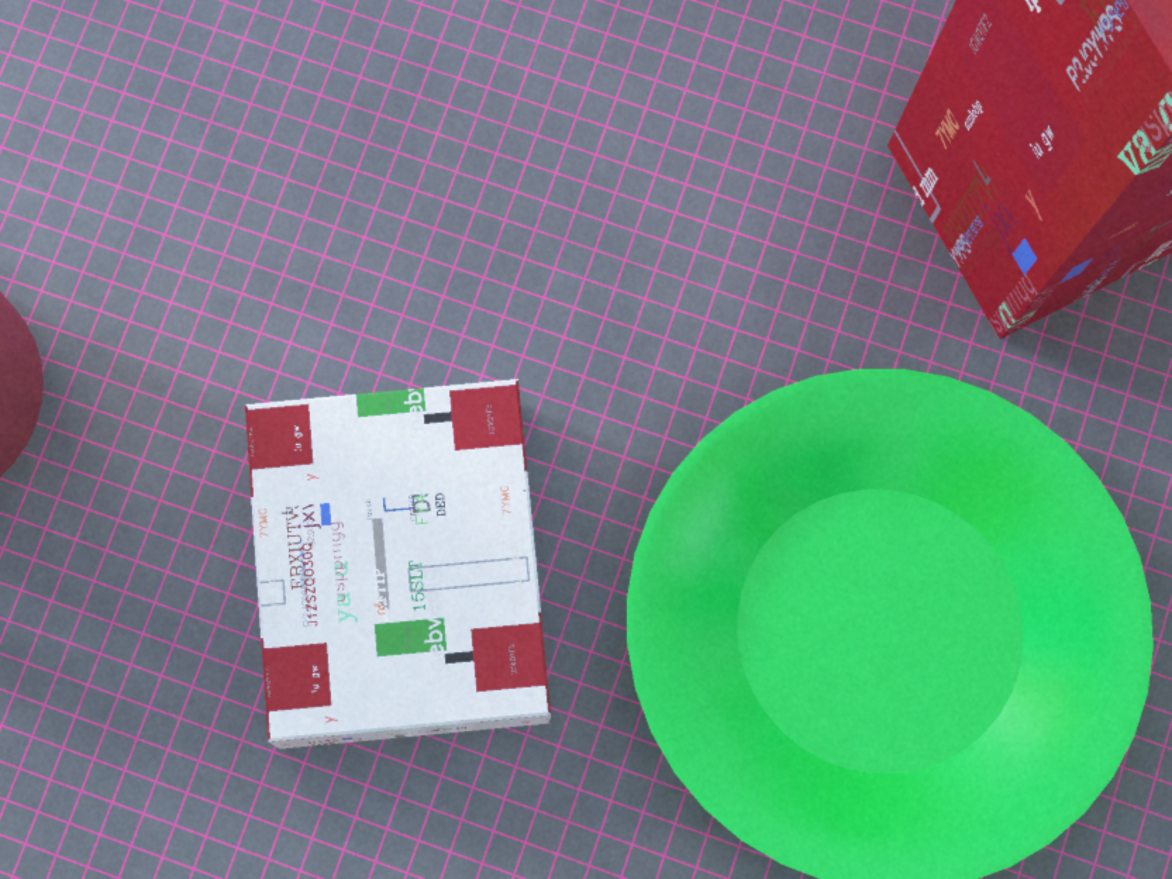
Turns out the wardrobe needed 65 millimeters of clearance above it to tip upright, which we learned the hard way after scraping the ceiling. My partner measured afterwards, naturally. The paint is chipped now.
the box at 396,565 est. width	75 millimeters
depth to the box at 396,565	575 millimeters
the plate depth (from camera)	594 millimeters
